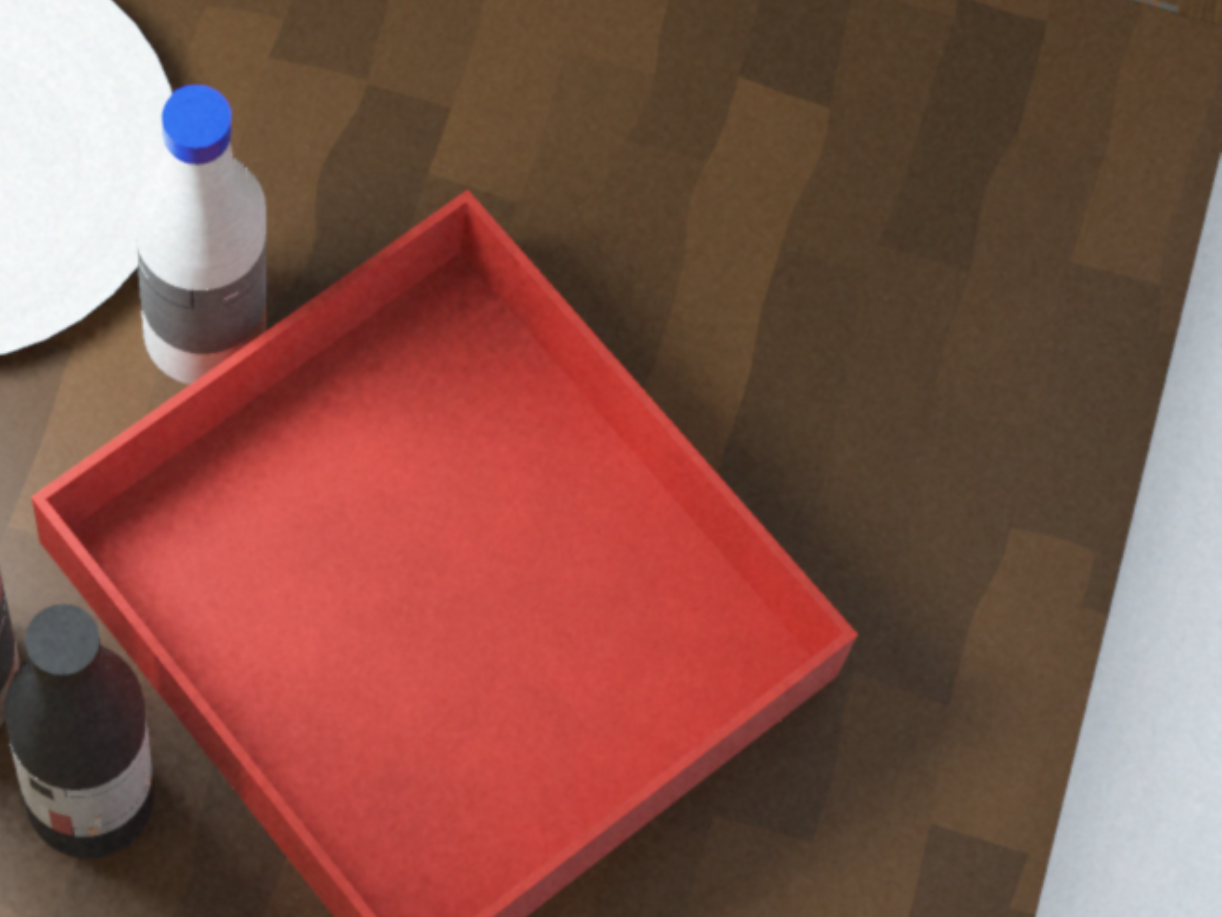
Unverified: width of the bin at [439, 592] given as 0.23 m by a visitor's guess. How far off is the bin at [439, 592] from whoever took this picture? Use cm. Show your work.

Actual size ≈ 26.6 cm
Edges: (212, 761), (659, 409)
Apparent size = √((659 − 212)² + (761 − 409)²) = 569 px
Focal length ≈ 3440 px
Depth = focal length × actual size / apparent size = 3440 × 26.6 / 569 = 160.8 cm
